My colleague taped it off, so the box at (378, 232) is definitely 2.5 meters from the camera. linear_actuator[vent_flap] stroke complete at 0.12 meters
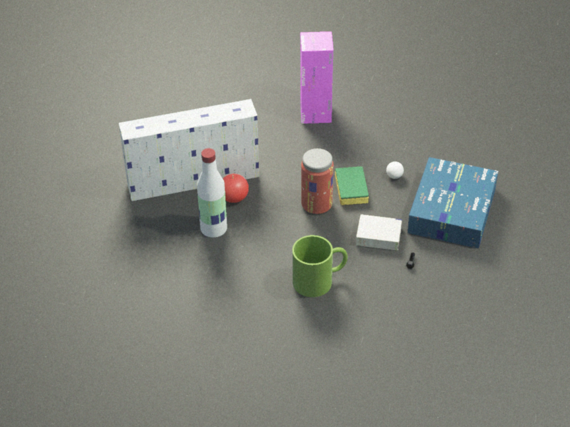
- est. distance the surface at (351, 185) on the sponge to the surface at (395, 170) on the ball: 0.1 meters
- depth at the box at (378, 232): 2.5 meters
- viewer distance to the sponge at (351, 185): 2.6 meters
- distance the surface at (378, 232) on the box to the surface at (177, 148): 0.45 meters
